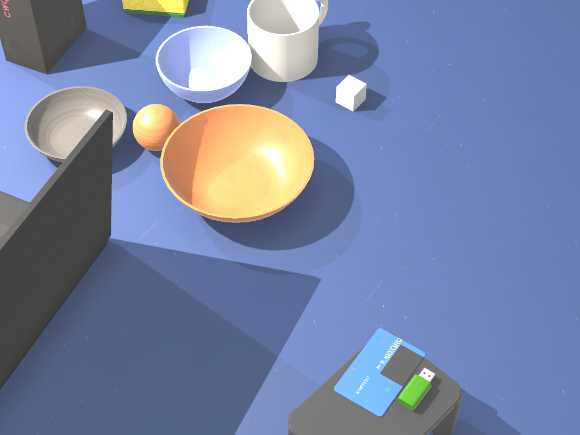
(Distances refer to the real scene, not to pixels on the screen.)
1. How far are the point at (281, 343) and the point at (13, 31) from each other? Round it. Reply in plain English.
Approximately 55 cm.
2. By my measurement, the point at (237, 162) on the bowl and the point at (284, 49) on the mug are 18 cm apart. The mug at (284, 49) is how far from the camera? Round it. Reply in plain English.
150 cm from the camera.
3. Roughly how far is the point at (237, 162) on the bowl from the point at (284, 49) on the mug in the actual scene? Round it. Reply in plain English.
18 cm
